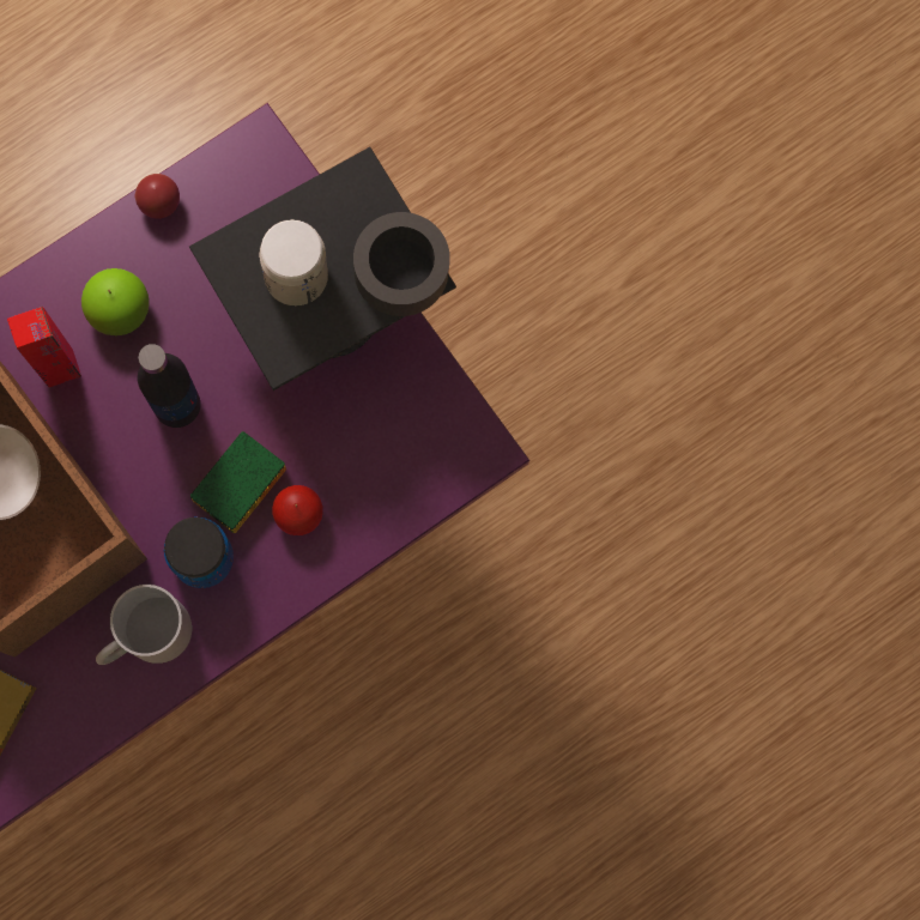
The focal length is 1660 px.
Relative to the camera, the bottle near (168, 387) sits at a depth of 1.93 m.
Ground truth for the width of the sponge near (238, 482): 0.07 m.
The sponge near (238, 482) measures 0.07 m across.
